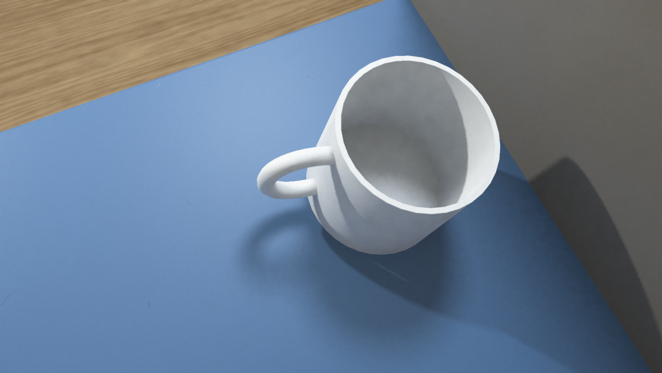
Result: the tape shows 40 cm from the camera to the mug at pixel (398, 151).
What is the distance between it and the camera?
Depth: 40 cm.

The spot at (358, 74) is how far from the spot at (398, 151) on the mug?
9 cm

